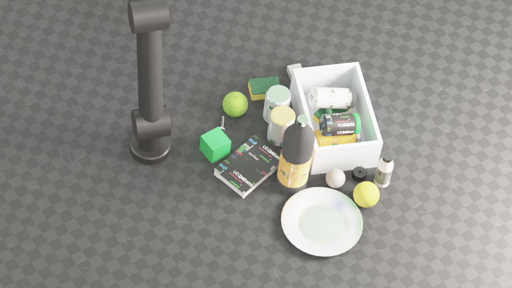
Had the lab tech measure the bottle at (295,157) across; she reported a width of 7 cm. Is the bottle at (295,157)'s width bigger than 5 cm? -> yep
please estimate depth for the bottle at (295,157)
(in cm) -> 354 cm
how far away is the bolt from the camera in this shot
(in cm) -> 375 cm
